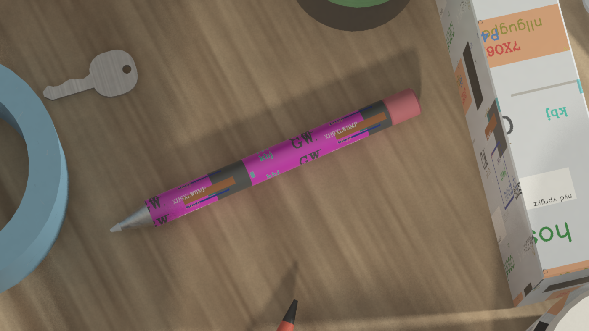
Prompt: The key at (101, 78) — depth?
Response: I'd estimate 94.8 cm.

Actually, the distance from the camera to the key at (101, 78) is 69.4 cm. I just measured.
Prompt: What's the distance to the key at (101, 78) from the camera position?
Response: It's 69.4 cm.

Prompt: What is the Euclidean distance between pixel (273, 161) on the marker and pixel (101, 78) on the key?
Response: It comes to 6.3 cm.

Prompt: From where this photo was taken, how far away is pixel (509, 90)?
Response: The depth is 63.3 cm.

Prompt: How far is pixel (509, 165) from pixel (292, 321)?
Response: Straight line: 9 cm.

